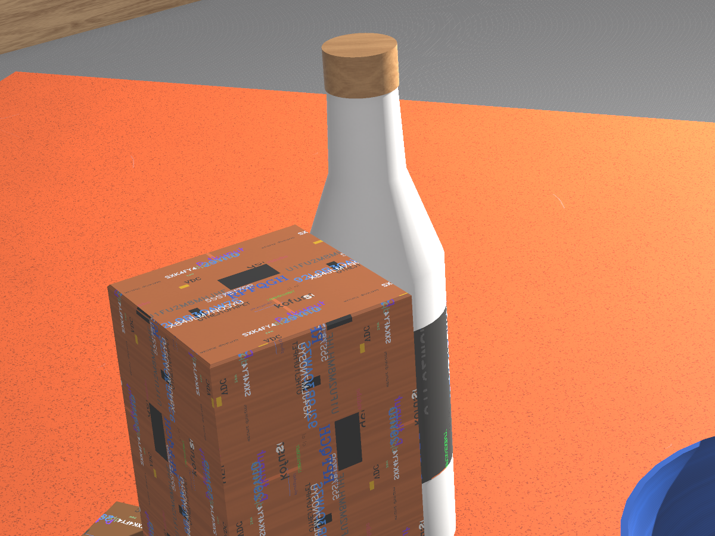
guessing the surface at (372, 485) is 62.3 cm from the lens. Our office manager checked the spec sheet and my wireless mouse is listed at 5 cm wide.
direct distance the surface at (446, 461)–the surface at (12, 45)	336.2 cm
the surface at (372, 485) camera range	53.5 cm
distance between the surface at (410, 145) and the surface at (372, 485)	65.1 cm
